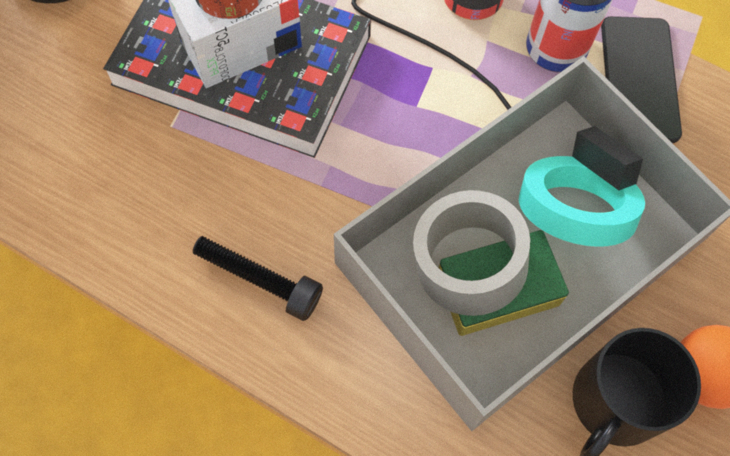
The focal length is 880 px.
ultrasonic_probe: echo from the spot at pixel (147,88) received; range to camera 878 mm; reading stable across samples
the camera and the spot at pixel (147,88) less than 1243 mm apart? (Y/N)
Y
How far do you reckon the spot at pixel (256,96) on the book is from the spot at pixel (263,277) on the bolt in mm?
187 mm
